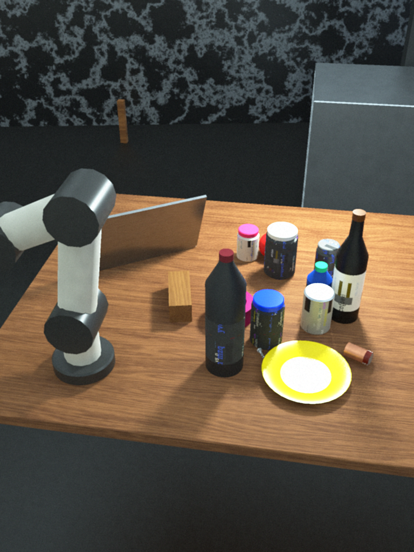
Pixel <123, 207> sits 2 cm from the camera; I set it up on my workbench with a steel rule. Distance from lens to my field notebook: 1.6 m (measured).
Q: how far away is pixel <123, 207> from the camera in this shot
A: 2 cm can't be right. It looks like about 2.02 m.
